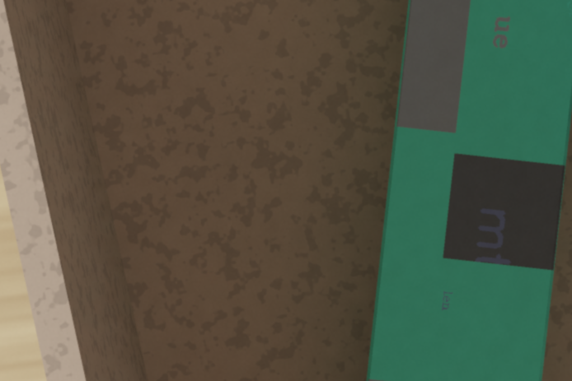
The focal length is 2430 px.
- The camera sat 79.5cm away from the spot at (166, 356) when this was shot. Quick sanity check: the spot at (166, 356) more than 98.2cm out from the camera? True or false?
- False
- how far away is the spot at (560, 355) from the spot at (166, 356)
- ~12.9cm
